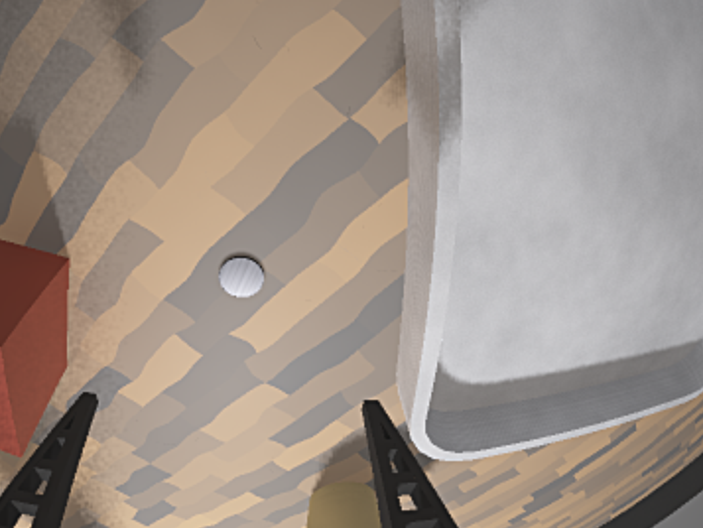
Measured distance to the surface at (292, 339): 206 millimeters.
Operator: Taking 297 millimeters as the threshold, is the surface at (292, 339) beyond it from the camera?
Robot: no
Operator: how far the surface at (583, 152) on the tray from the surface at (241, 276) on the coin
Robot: 171 millimeters
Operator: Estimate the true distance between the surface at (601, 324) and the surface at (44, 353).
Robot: 307 millimeters
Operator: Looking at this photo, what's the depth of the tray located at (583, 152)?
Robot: 178 millimeters.
